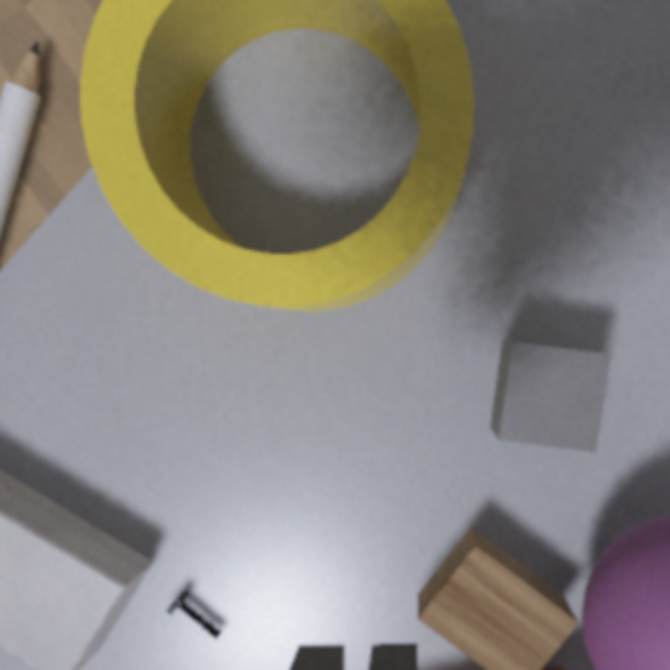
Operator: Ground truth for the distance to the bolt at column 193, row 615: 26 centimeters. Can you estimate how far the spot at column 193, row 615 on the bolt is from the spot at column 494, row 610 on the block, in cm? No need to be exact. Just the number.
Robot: 11
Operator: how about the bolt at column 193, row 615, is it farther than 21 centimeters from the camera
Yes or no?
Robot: yes
